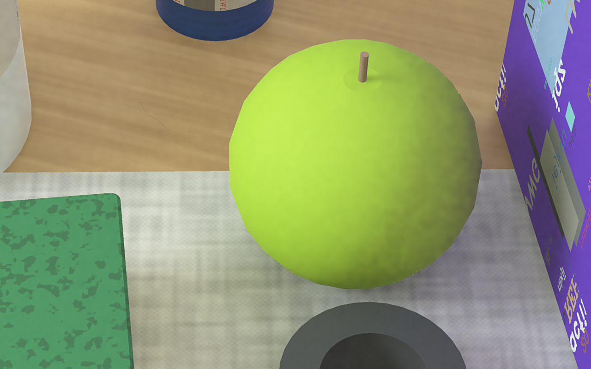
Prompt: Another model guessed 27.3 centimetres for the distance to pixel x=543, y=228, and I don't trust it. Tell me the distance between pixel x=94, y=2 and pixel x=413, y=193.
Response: About 19.1 centimetres.

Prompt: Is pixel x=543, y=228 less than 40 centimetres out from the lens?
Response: Nope.

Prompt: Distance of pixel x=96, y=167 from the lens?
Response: About 51.4 centimetres.

